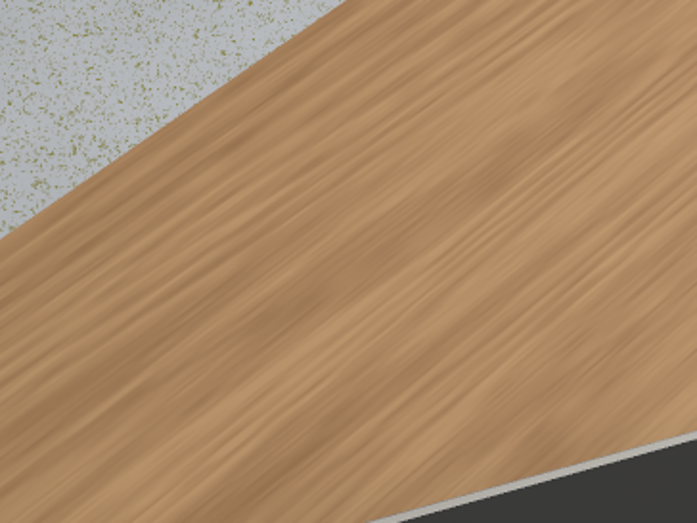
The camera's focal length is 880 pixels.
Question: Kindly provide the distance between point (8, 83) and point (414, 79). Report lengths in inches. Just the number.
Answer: 5

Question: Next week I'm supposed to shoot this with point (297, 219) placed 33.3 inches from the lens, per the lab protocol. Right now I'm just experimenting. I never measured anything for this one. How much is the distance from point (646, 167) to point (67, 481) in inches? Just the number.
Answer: 7.9

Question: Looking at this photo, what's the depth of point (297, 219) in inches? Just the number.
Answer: 10.7

